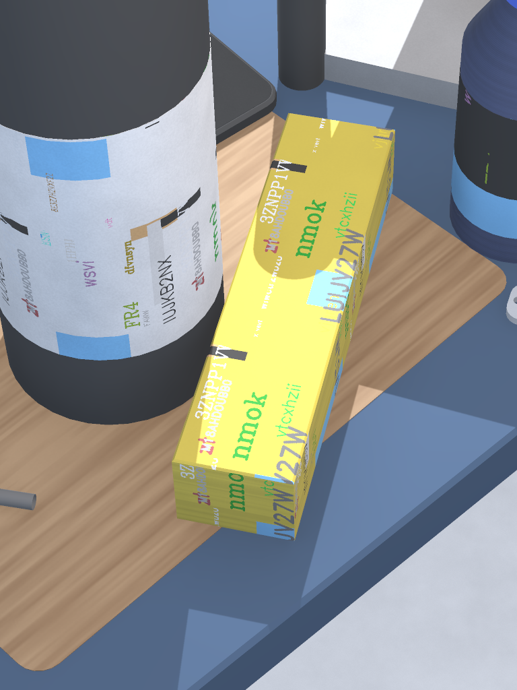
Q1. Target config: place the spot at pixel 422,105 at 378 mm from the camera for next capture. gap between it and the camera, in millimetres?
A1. Relative to the camera, the spot at pixel 422,105 sits at a depth of 881 mm.

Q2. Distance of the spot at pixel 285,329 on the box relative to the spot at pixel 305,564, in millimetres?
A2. Between the spot at pixel 285,329 on the box and the spot at pixel 305,564, the distance is 88 mm.

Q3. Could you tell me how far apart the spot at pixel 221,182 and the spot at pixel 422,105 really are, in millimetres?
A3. Measured point to point, the spot at pixel 221,182 and the spot at pixel 422,105 are 99 mm apart.

